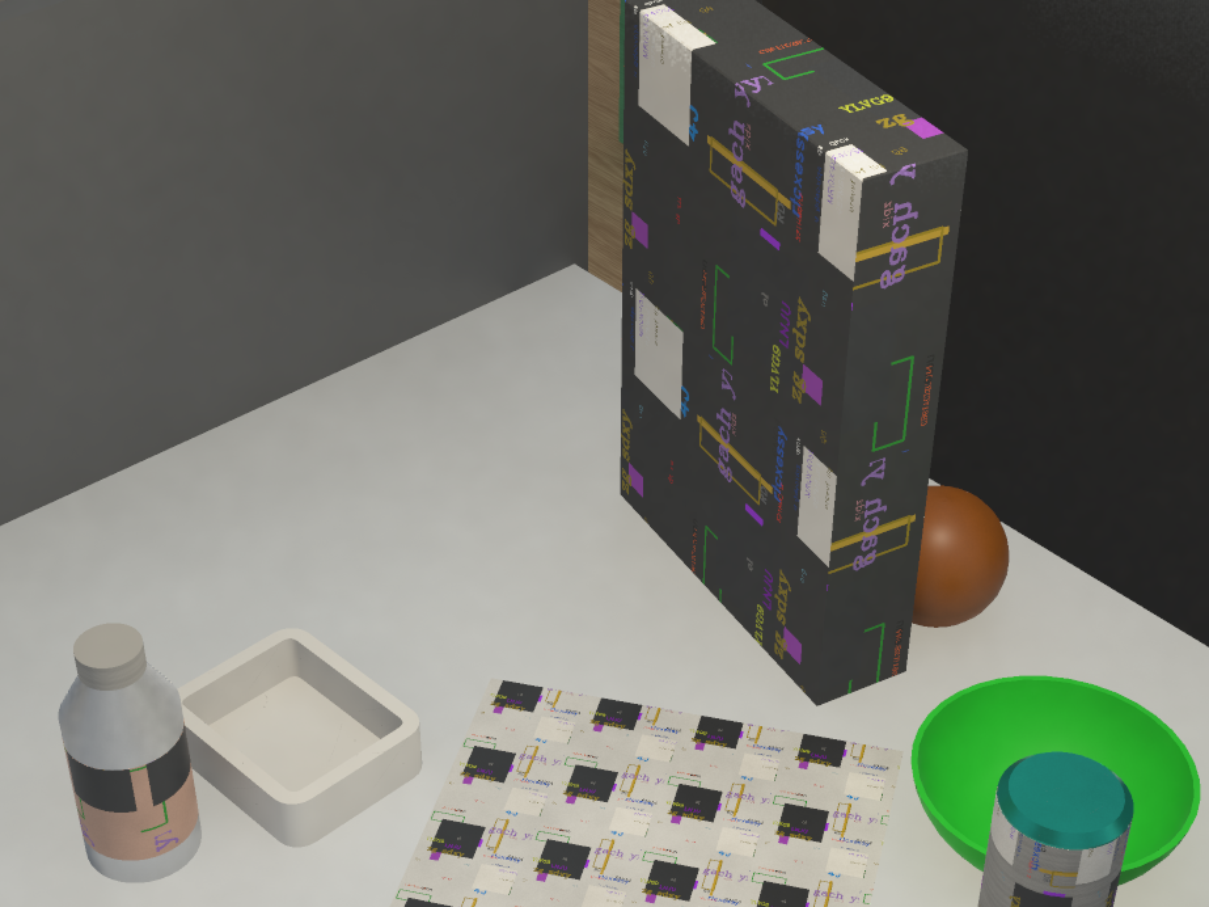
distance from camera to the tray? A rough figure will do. Roughly 108 centimetres from the viewpoint.
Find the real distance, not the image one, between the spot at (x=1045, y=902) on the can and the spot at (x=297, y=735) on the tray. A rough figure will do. I get 39 centimetres.
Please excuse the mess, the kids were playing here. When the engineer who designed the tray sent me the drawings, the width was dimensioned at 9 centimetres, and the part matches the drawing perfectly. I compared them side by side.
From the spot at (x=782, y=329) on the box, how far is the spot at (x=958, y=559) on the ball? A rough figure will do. Straight line: 16 centimetres.
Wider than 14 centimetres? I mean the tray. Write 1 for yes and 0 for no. 0
